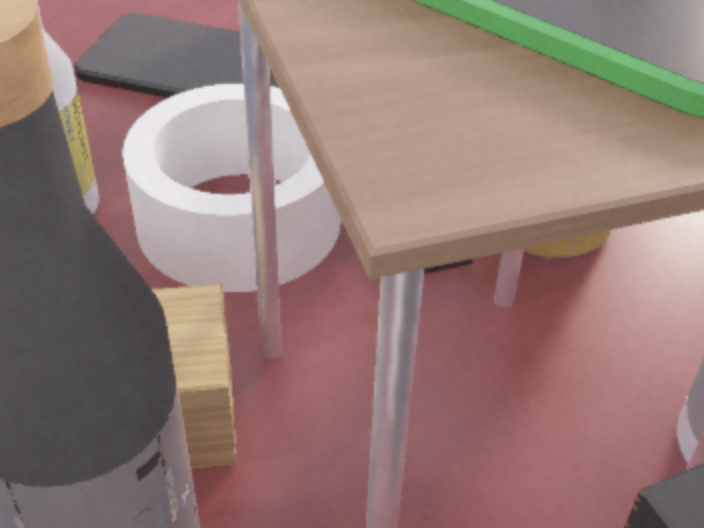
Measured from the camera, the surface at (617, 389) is 42.2 cm away.
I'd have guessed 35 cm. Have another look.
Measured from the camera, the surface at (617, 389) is 42.2 cm away.
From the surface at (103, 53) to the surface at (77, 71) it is 2.2 cm.
